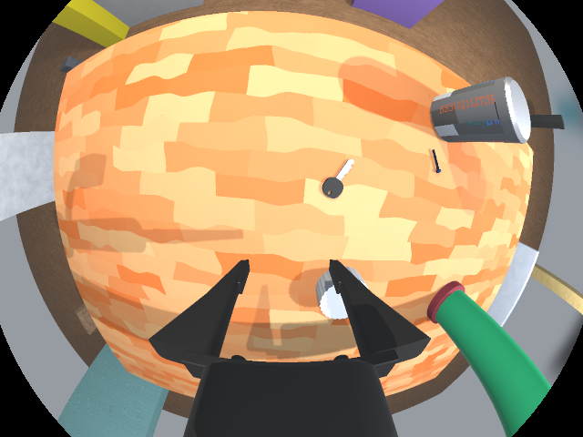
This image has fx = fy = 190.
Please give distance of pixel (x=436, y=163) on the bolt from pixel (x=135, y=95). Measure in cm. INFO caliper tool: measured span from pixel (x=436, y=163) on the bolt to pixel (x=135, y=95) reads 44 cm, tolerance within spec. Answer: 44 cm
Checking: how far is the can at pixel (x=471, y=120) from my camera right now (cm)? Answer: 13 cm
